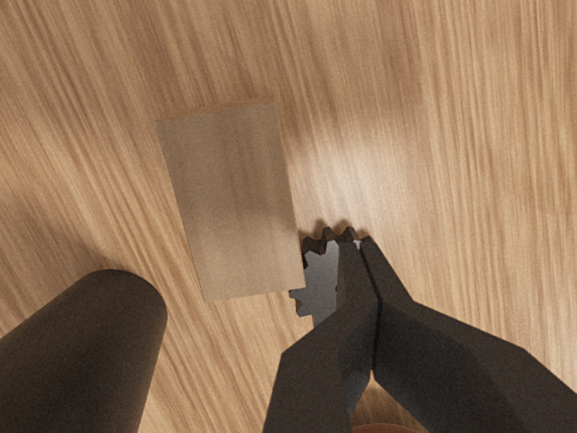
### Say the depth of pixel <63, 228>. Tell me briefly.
Approximately 7.5 in.

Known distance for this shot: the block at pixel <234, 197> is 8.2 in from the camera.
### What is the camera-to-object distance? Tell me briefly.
That's given as 8.2 in.

